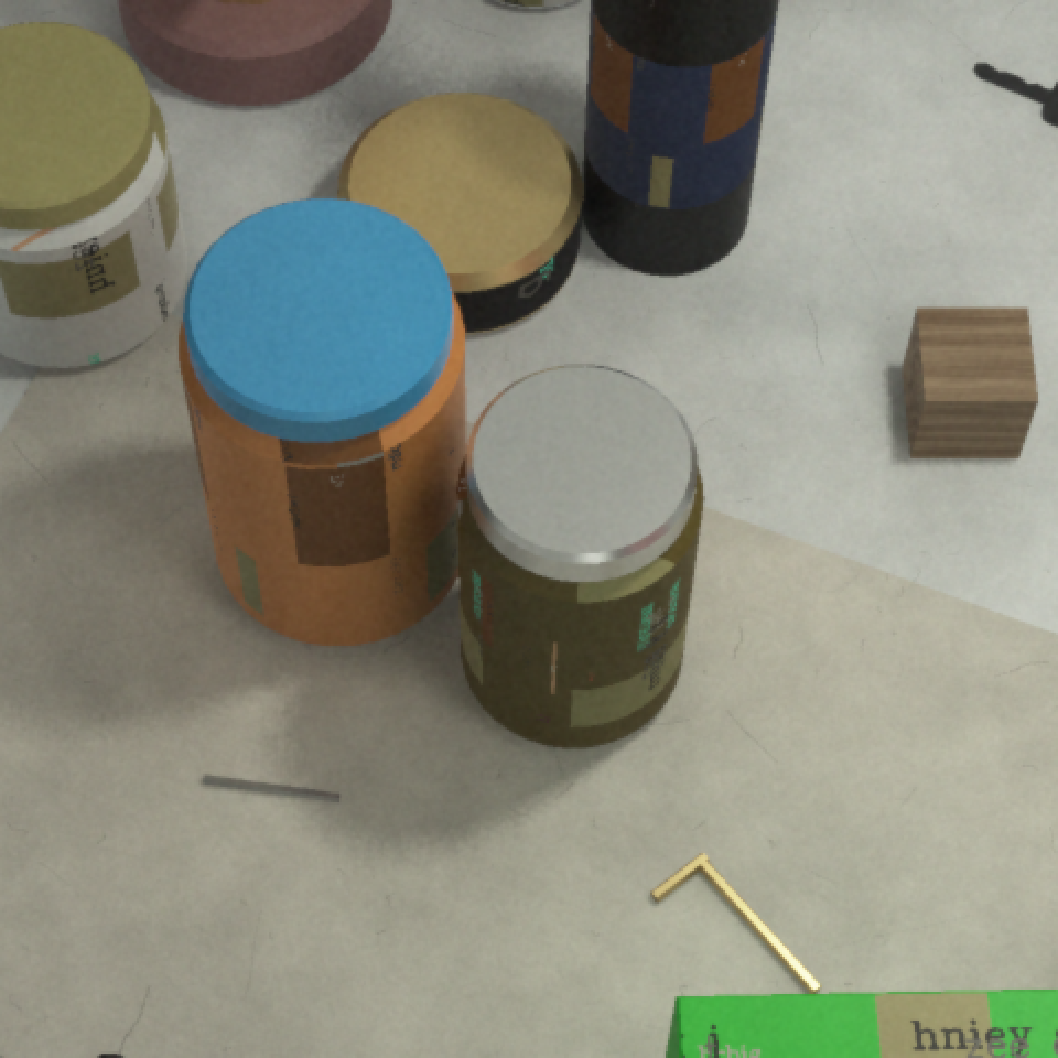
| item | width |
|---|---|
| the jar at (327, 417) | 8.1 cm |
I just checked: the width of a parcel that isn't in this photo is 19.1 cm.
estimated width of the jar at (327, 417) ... 8.1 cm
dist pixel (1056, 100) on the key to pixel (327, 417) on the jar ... 36 cm
